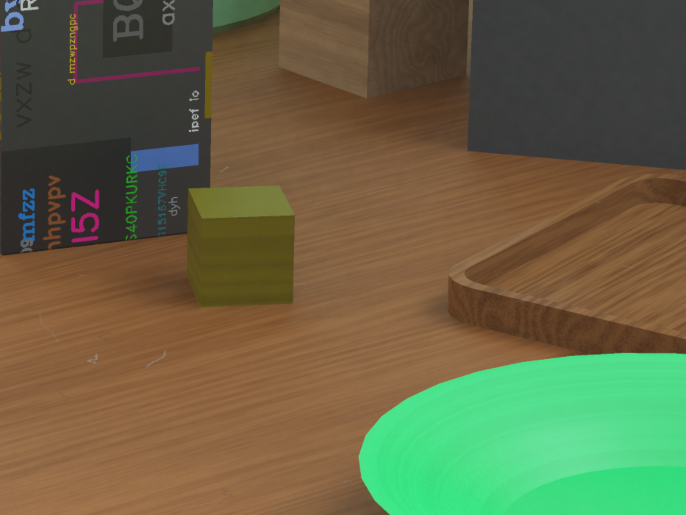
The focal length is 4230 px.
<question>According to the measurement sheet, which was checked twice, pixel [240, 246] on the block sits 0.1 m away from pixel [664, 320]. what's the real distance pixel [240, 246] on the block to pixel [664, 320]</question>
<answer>0.1 m, as you mentioned.</answer>
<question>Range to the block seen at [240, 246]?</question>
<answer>That's 0.987 m.</answer>
